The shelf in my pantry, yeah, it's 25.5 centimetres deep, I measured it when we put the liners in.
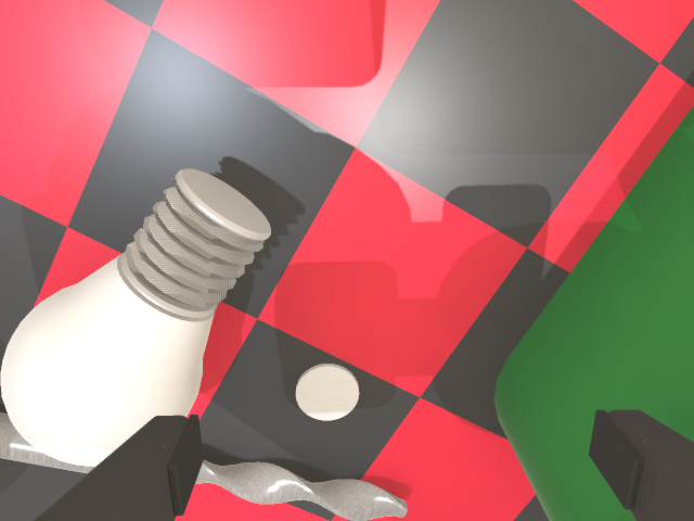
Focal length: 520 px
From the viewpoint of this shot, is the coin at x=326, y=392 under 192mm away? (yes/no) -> yes
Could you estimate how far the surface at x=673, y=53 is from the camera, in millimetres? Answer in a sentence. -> It's about 136mm away.
